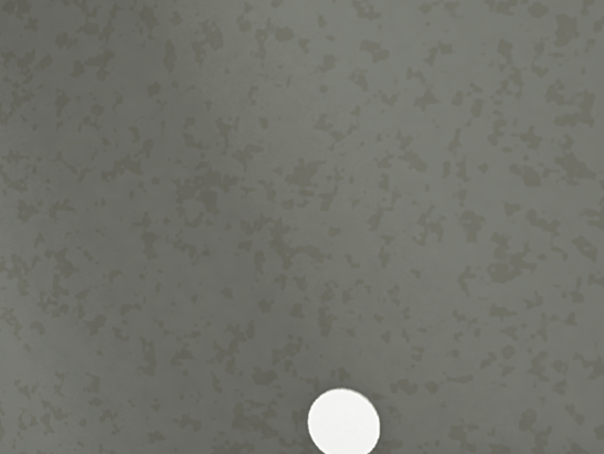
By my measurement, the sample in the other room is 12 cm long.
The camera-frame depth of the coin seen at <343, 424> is 15.8 cm.
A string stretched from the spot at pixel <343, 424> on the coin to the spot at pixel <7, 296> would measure 12.5 cm.
